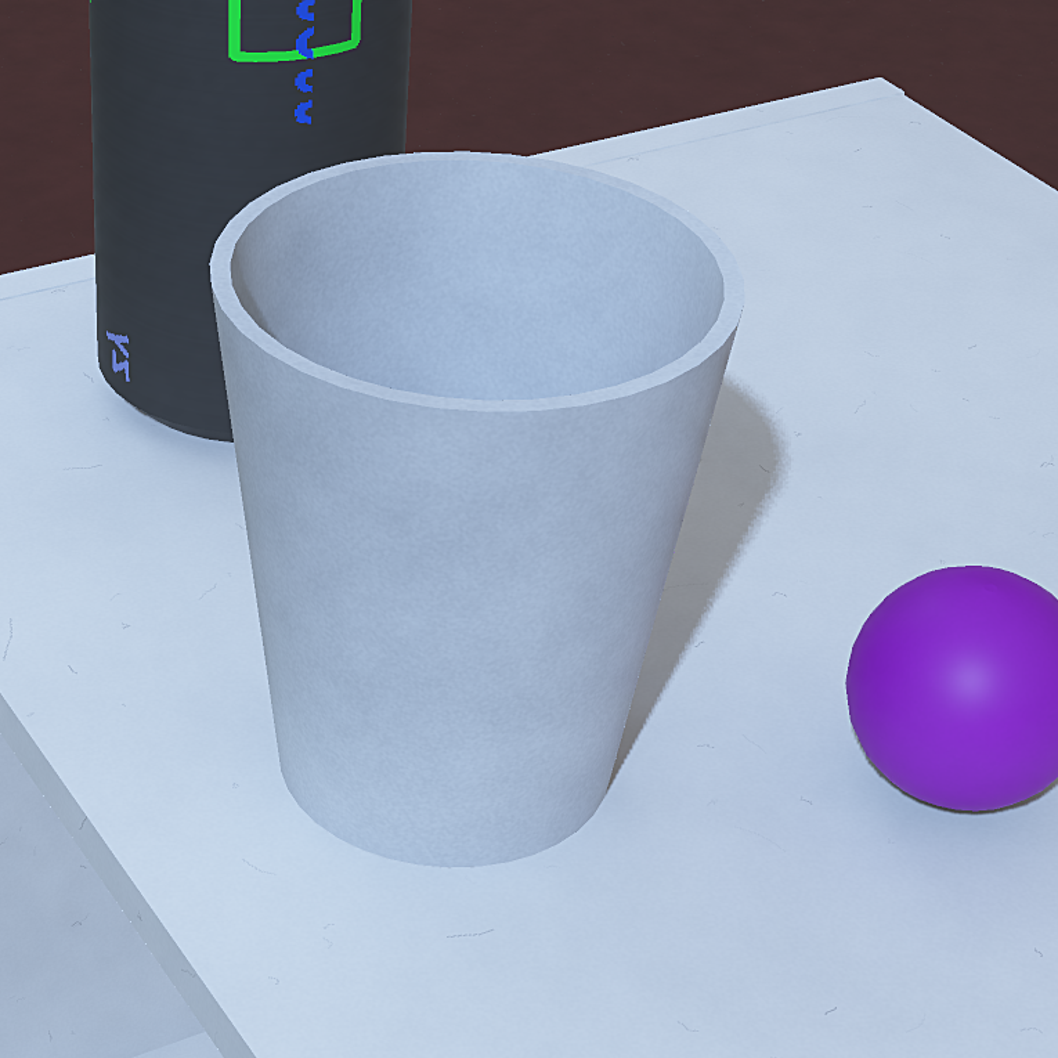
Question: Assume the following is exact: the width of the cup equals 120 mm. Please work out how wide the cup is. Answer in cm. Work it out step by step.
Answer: Real span: about 12.0 cm (from the question)
So the width is 12.0 cm.
